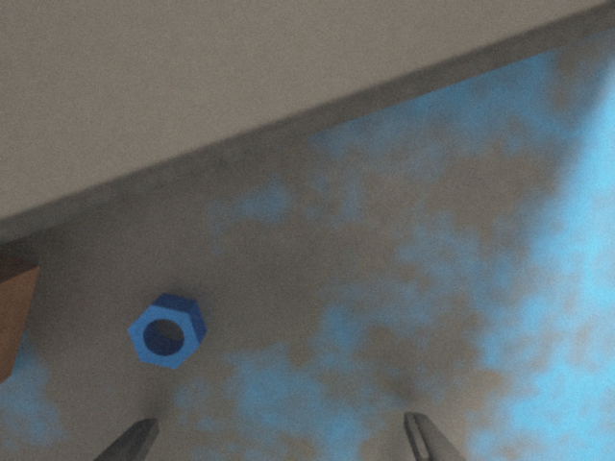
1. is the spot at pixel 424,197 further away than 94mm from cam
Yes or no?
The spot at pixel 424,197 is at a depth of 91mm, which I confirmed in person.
No
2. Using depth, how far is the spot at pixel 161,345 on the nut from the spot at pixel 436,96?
Straight line: 90mm.
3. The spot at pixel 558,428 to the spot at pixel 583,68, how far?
Straight line: 97mm.
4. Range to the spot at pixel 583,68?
It's 86mm away.
